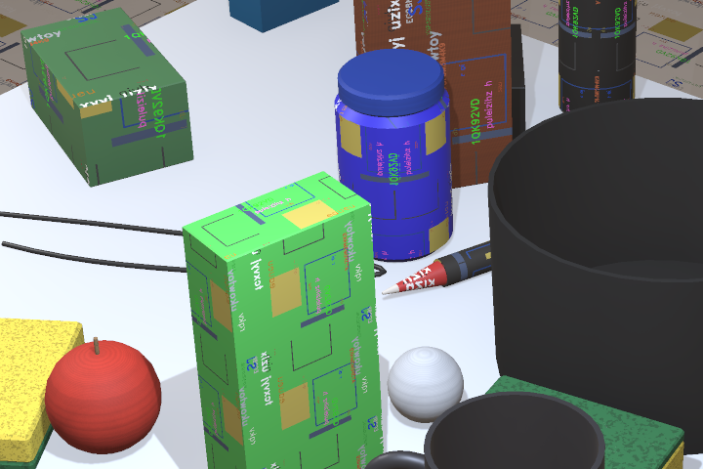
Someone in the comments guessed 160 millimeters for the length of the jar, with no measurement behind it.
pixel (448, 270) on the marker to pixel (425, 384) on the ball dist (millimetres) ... 147
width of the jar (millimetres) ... 69
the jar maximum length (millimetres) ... 132
